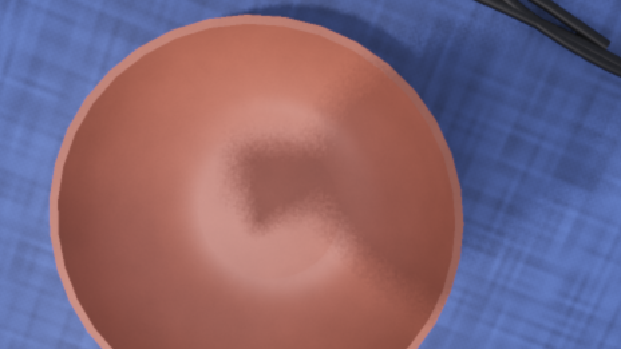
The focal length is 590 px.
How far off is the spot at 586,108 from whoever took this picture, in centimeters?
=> 24.3 cm
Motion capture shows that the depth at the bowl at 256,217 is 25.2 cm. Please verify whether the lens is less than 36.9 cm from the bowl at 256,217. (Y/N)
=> Y
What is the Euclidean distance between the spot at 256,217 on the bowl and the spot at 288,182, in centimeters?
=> 2 cm
